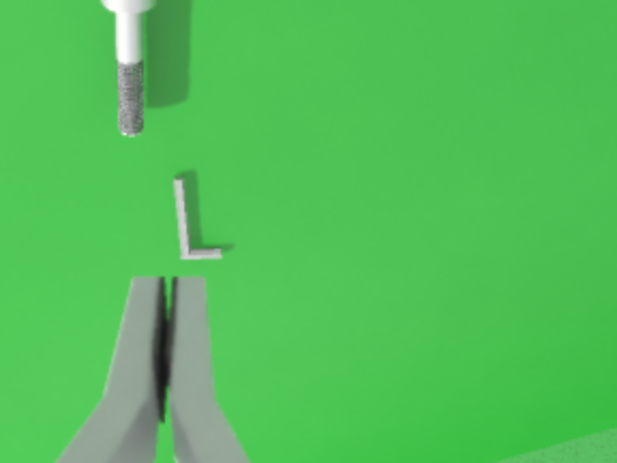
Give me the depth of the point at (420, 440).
38.3 cm.
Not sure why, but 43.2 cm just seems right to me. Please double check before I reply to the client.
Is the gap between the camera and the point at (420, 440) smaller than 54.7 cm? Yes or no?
Yes.
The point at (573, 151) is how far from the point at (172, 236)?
14 cm.
